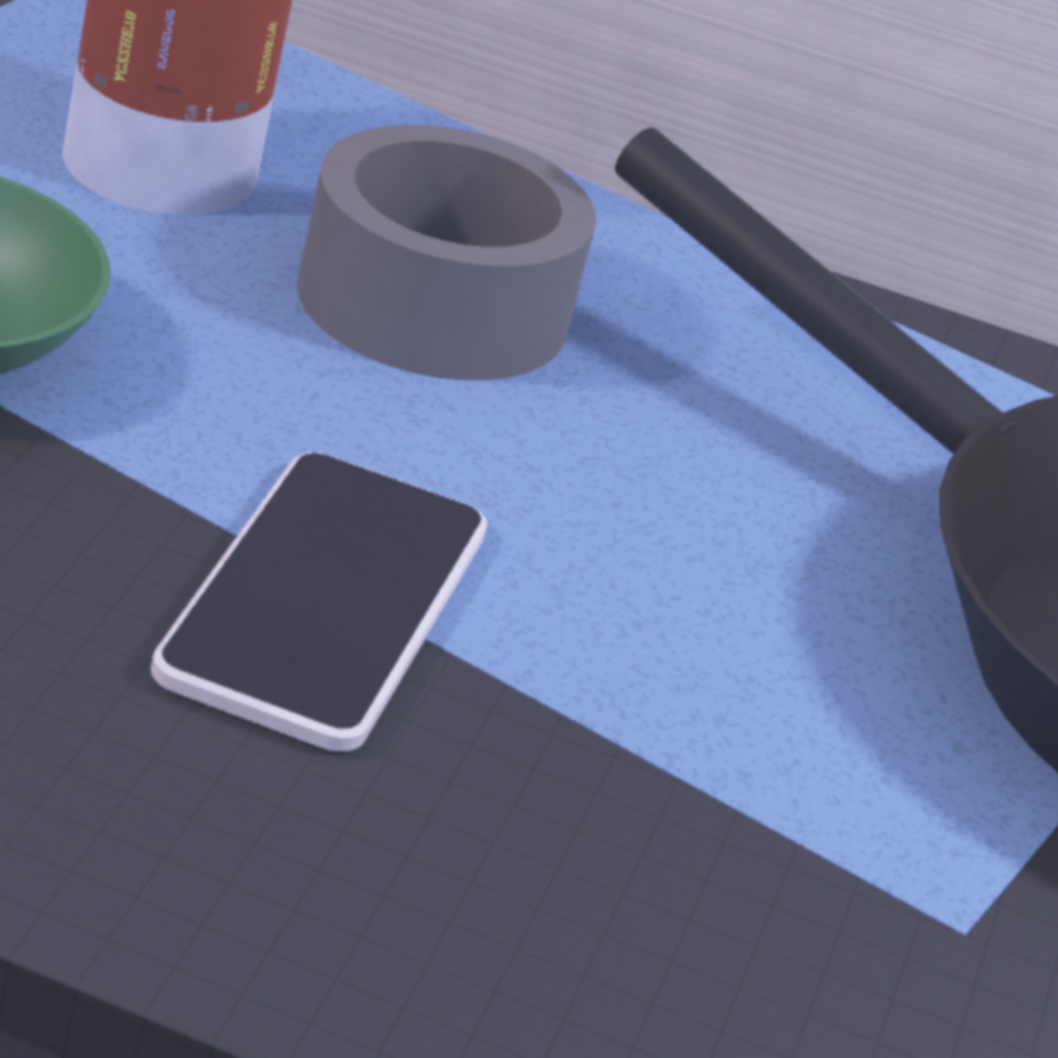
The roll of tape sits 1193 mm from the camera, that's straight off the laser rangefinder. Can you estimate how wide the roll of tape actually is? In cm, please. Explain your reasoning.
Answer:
Distance ≈ 119.3 cm (your figure)
Endpoints: (309, 218), (577, 286)
Apparent size = sqrt((577 - 309)^2 + (286 - 218)^2) = 276 px
Focal length ≈ 3230 px
True size = distance * apparent size / focal length = 119.3 * 276 / 3230 = 10.2 cm
